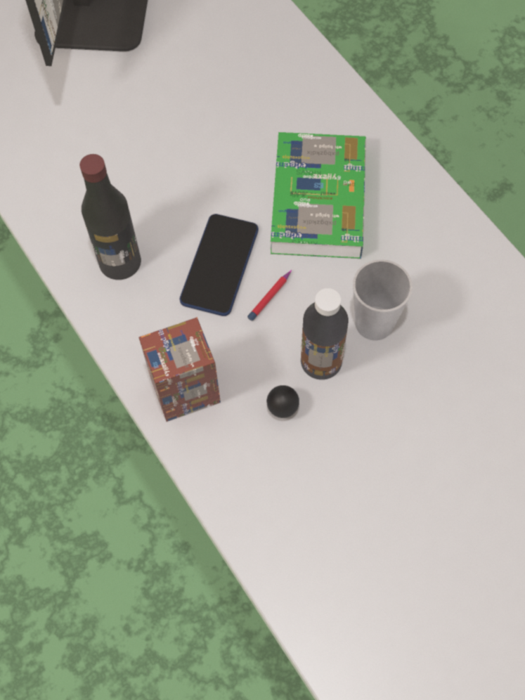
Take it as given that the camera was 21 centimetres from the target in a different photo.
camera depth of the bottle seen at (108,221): 122 centimetres
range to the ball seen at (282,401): 123 centimetres
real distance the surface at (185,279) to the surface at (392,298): 29 centimetres
